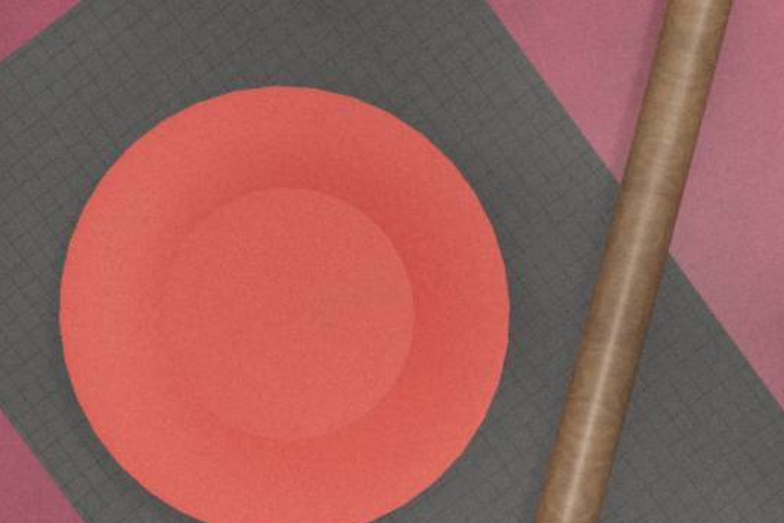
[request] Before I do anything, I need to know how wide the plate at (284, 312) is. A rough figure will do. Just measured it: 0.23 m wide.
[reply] It's 0.23 m.
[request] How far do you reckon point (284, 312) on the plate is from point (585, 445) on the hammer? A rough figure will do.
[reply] It comes to 0.17 m.
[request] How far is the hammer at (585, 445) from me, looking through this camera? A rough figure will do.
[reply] 1.01 m.
